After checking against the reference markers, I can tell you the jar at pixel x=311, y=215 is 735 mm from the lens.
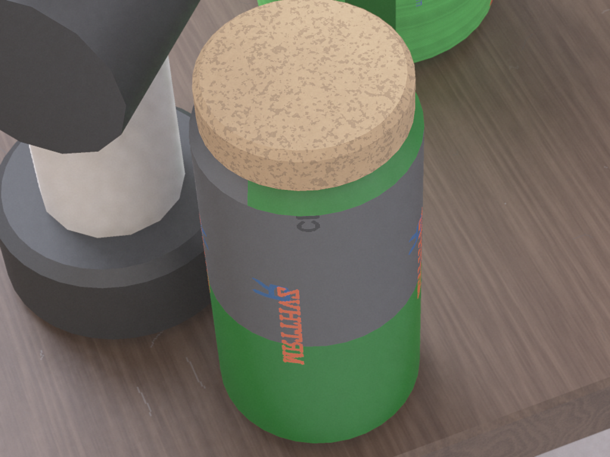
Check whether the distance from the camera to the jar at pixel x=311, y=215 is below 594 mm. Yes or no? No
